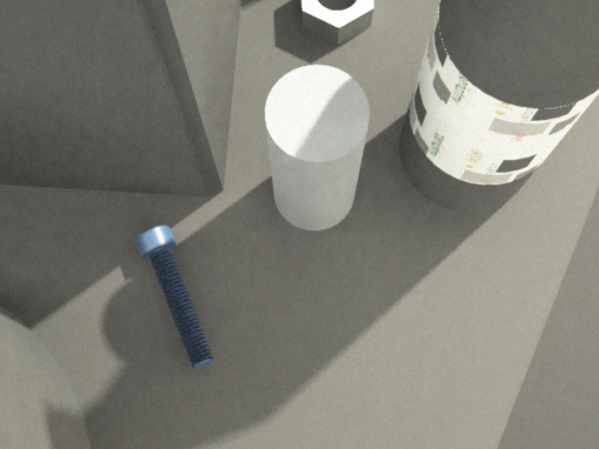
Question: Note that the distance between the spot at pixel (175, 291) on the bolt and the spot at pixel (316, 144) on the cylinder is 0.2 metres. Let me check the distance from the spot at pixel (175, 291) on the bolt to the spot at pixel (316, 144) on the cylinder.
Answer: 0.2 metres.

